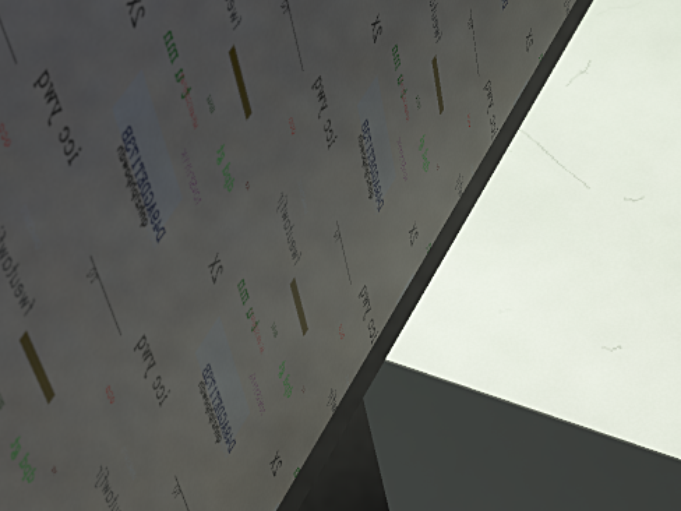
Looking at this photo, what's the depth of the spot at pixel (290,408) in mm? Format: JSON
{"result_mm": 391}

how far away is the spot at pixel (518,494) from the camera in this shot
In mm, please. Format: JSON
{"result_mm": 567}

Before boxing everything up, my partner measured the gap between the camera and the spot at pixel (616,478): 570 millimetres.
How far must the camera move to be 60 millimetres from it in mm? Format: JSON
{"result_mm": 510}

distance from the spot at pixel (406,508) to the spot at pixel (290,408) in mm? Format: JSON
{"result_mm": 188}

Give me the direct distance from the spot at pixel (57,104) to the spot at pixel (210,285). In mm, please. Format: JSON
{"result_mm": 71}

